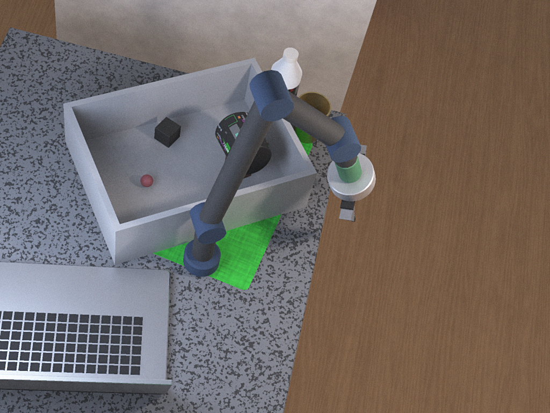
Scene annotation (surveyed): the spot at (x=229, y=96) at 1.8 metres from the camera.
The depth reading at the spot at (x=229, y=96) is 1.8 metres.
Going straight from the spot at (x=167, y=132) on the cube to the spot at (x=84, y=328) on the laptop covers 0.4 metres.
